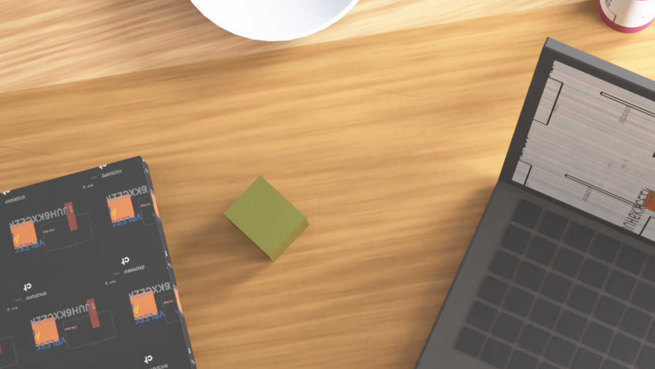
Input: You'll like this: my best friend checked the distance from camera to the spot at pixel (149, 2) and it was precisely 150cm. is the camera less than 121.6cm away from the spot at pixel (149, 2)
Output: No
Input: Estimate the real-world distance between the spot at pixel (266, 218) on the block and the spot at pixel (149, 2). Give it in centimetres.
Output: Approx. 25.6cm
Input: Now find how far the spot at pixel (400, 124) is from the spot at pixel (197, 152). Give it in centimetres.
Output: Approx. 19.4cm
